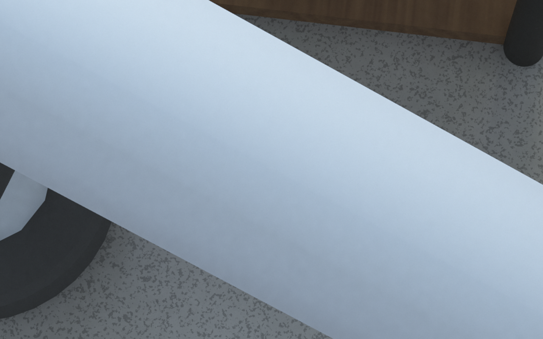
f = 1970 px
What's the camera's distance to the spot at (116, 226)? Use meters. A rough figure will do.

0.95

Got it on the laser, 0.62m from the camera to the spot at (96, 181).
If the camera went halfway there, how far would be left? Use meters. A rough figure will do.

0.31

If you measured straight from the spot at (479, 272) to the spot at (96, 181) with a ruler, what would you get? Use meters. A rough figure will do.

0.12

